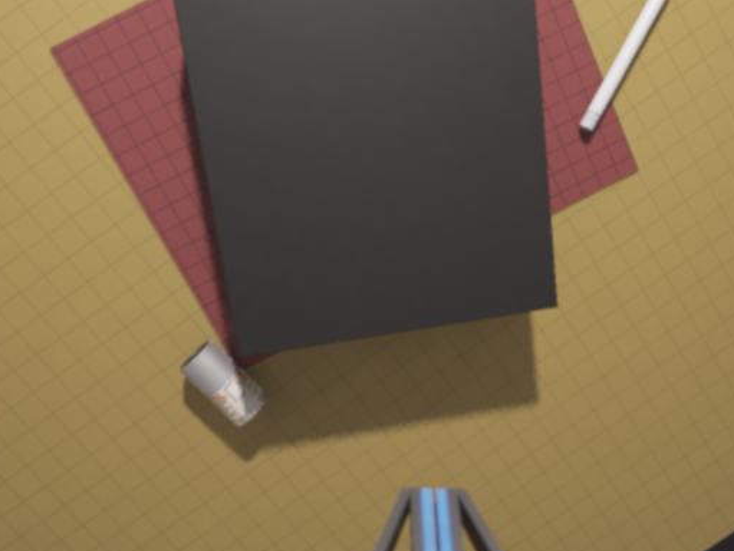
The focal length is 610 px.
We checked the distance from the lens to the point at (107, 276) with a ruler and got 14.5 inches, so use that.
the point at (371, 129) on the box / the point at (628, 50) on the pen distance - 6.8 inches
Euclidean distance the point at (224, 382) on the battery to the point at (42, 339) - 4.6 inches
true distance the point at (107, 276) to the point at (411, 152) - 7.8 inches
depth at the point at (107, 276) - 14.5 inches
